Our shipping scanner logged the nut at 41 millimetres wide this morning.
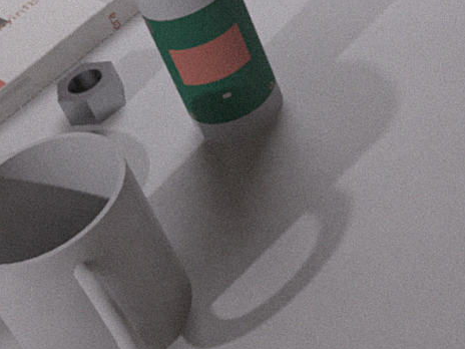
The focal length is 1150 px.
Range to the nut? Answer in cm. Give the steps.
True size ≈ 4.1 cm (as stated)
Edges: (61, 108), (119, 79)
Size in the image = √((119 - 61)² + (108 - 79)²) = 65 px
Distance from the camera = focal length · true size / size in the image = 1150 · 4.1 / 65 = 72.5 cm
